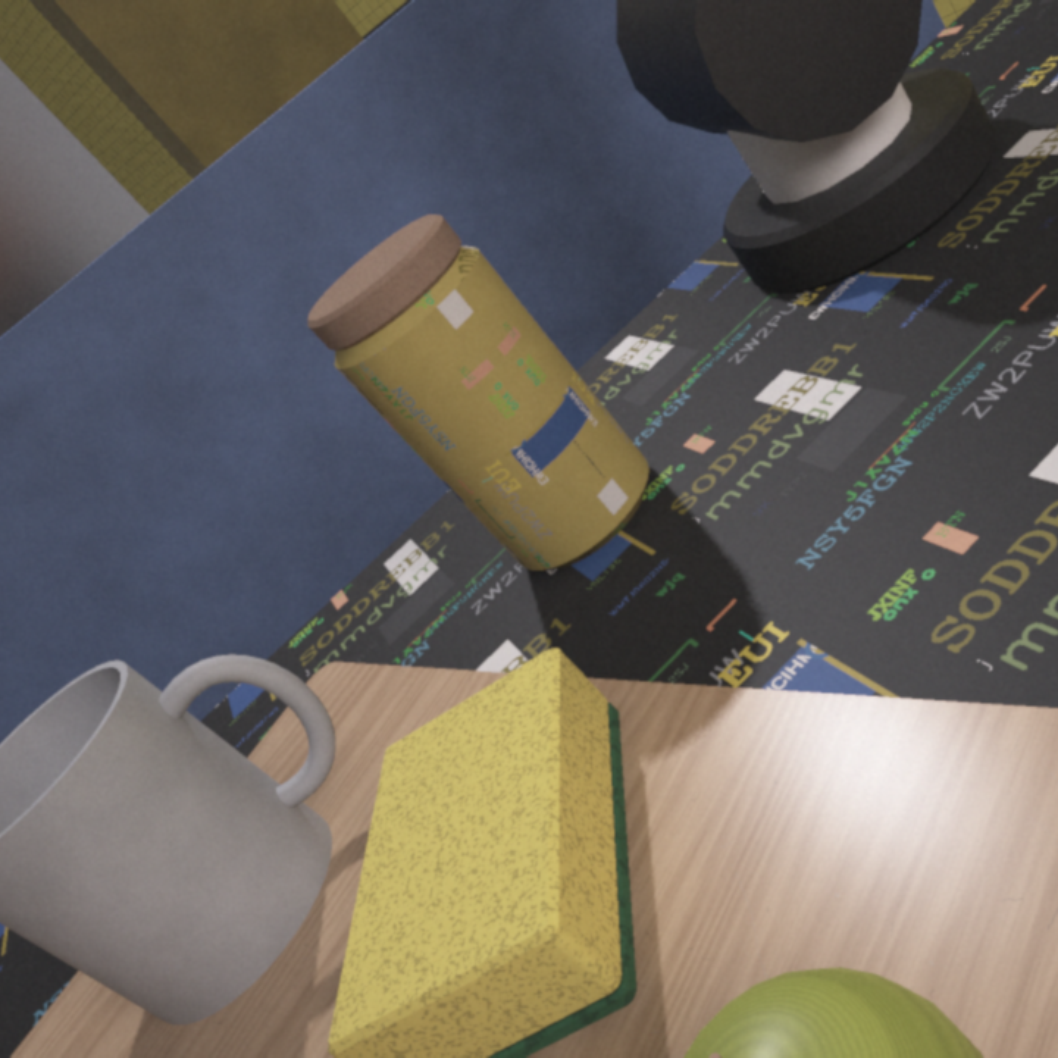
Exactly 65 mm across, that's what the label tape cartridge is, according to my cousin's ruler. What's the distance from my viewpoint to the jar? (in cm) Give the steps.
True size: about 7.0 cm
Edge pixels: (420, 456), (552, 341)
Size in the image = sqrt((552 - 420)^2 + (456 - 341)^2) = 175 px
Focal length: about 1110 px
Distance = focal length * true size / size in the image = 1110 * 7.0 / 175 = 44.4 cm
